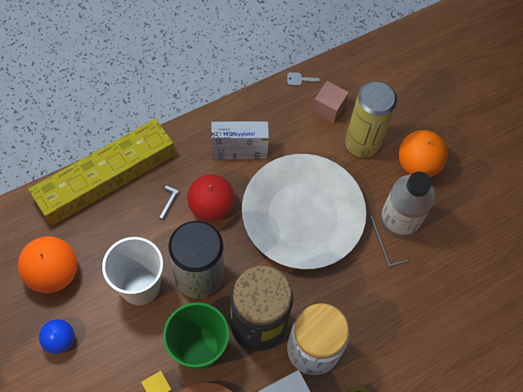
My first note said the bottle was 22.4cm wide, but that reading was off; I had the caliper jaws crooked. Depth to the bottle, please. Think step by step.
True span: about 5.6 cm
Opposite edges: (389, 194), (427, 214)
Span in pixels = sqrt((427 - 389)^2 + (214 - 194)^2) = 43 px
Focal length: about 770 px
Depth = focal length * true span / span in pixels = 770 * 5.6 / 43 = 100.3 cm
